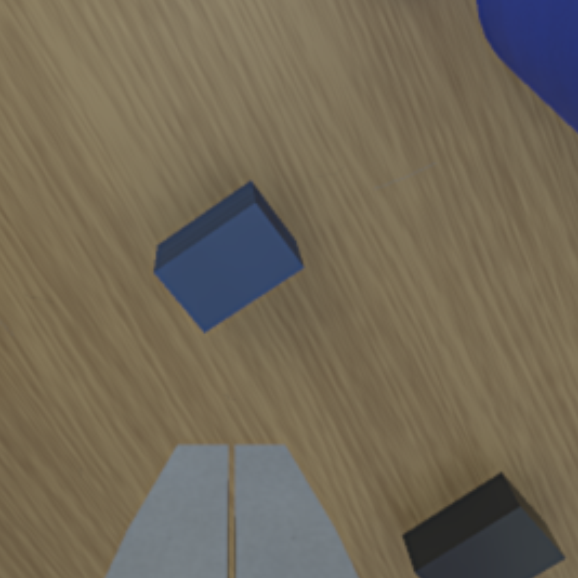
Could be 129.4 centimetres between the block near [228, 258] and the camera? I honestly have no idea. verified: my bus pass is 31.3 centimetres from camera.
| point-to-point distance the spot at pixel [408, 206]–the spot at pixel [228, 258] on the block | 5.8 centimetres |
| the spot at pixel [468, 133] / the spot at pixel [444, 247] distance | 3.6 centimetres |
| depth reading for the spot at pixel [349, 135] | 22.5 centimetres |
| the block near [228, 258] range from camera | 21.6 centimetres |
